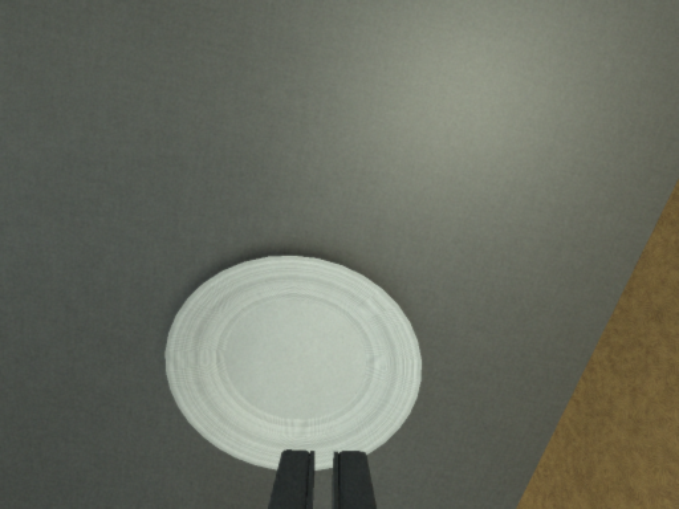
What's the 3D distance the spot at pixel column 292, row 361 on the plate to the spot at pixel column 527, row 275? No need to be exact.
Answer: 23 centimeters.
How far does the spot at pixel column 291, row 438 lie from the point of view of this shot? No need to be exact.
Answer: 44 centimeters.
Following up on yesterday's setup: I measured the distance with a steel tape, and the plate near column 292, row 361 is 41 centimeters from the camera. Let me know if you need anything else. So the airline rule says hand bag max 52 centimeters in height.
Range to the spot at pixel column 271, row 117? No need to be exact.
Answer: 33 centimeters.
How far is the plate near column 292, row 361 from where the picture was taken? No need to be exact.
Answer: 41 centimeters.
